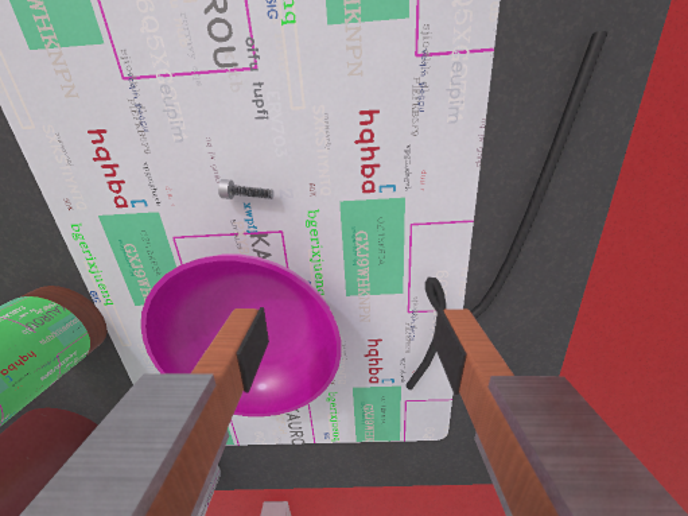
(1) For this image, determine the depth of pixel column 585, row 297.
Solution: It's roughly 102.4 centimeters from the lens.
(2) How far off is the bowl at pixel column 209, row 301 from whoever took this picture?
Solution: 19.5 centimeters from the camera.
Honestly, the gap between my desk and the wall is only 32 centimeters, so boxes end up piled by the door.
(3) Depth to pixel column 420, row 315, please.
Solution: The depth is 20.3 centimeters.
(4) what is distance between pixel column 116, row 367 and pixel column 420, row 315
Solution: 24.8 centimeters or so.
